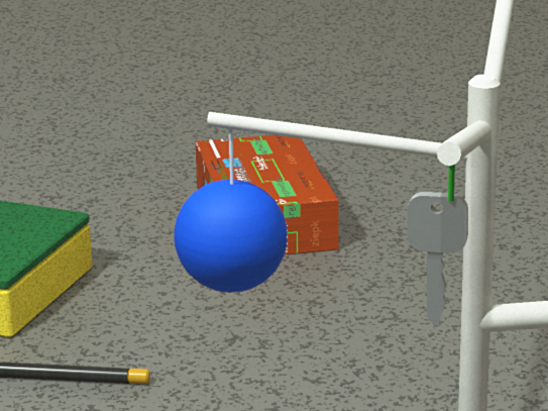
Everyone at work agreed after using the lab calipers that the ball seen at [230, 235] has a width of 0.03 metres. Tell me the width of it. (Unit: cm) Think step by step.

True size ~ 3.0 cm (given)
No estimate is needed, so the answer is 3.0 cm.
